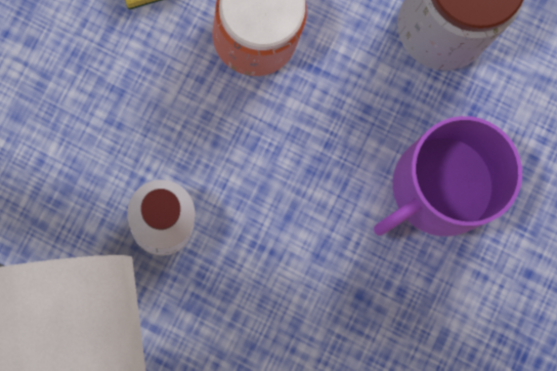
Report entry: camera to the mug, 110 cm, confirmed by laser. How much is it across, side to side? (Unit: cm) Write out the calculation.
Depth ≈ 110.0 cm (from the question)
Edge pixels: (393, 175), (521, 177)
Size in pixels = √((521 − 393)² + (177 − 175)²) = 128 px
Focal length ≈ 1370 px
True size = depth × size in pixels ÷ focal length = 110.0 × 128 ÷ 1370 = 10.3 cm
